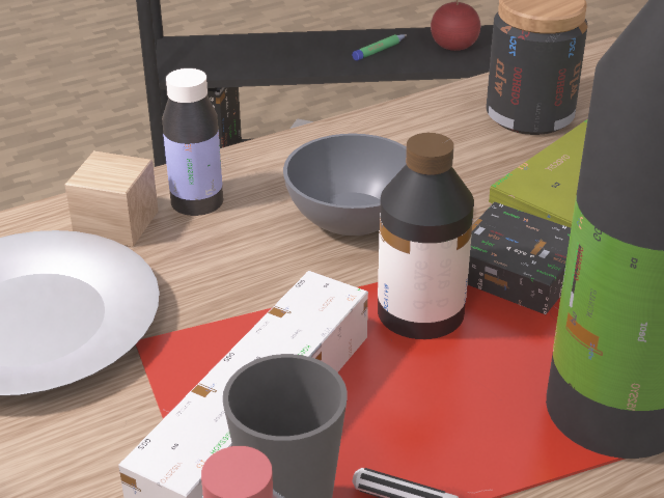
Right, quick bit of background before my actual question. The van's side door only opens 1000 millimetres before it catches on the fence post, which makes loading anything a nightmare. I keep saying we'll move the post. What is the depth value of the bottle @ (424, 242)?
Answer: about 718 millimetres
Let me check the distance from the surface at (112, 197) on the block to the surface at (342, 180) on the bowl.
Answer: about 189 millimetres
